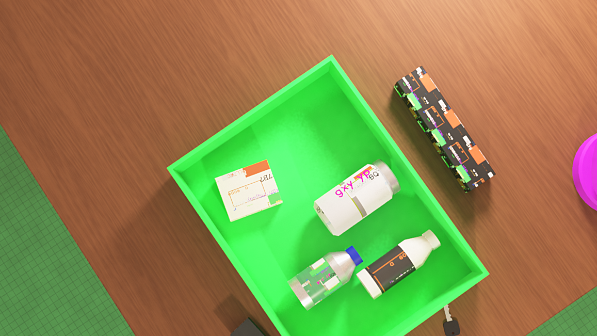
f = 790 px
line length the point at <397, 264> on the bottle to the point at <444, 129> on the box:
21.9 centimetres.
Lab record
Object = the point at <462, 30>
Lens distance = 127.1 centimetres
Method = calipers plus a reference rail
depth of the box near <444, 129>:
121.5 centimetres.
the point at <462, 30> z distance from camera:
127.1 centimetres.
